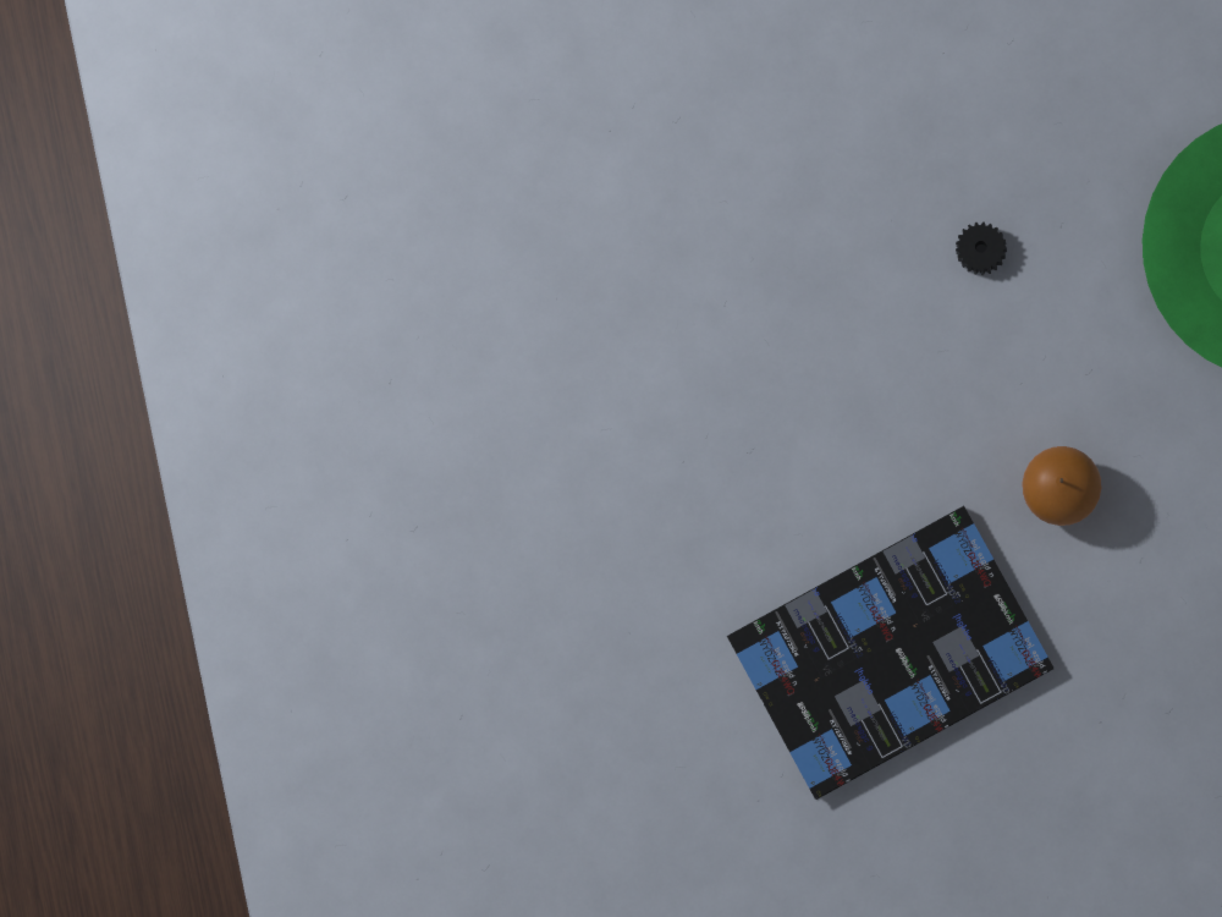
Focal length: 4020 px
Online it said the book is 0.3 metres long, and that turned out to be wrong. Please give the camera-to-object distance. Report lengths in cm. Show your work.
True span ≈ 20.4 cm
Edge pixels: (771, 717), (1008, 587)
Span in the image = √((1008 - 771)² + (717 - 587)²) = 270 px
Depth = focal length · true span / span in the image = 4020 · 20.4 / 270 = 303.7 cm
